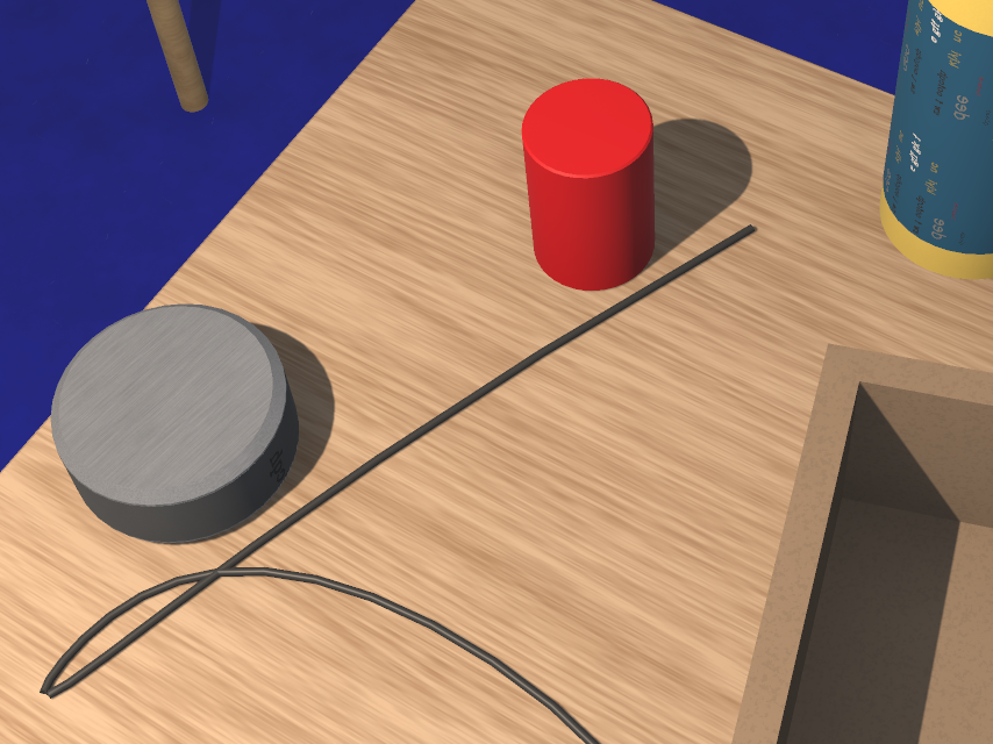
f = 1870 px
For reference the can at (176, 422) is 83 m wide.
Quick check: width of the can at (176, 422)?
I think there's been a mix-up: it looks like 83 mm, not 83 m.
